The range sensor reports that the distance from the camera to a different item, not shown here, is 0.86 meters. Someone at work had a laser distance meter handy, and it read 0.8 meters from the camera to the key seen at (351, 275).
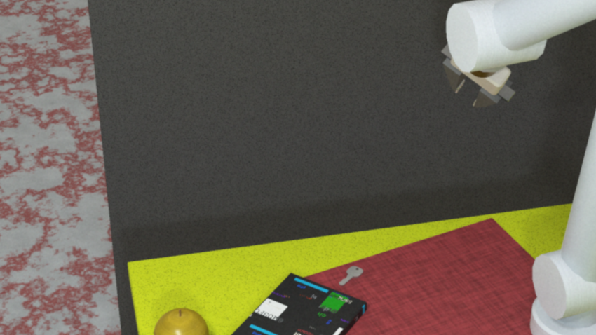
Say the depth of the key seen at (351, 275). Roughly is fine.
0.8 meters

